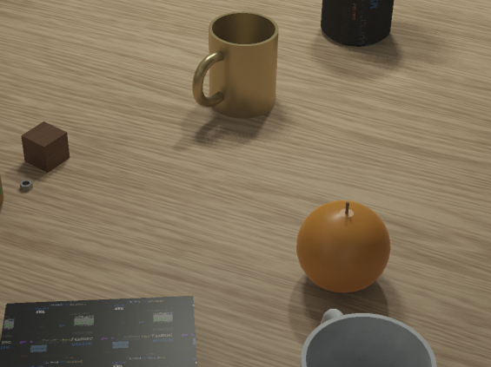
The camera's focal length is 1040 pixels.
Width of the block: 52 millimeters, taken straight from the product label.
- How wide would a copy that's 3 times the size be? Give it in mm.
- That comes to 156 millimeters.
